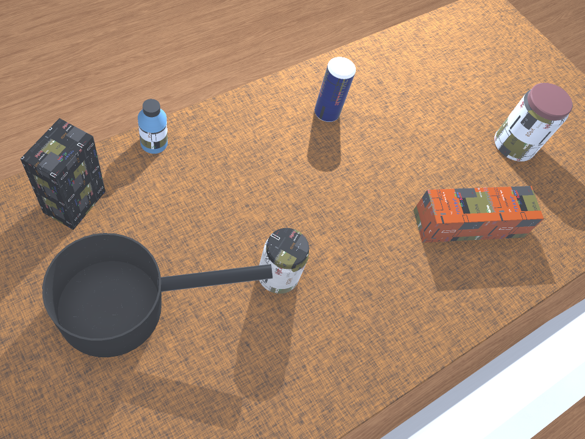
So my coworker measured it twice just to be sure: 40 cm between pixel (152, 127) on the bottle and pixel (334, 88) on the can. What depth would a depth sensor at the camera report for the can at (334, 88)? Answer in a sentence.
The depth is 128.6 cm.
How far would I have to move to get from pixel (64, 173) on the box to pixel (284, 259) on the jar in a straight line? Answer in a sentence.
I get 41.4 cm.
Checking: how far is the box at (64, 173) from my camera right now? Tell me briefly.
101.2 cm from the camera.
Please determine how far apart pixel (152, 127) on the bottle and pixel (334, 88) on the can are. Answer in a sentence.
It's 40 cm.
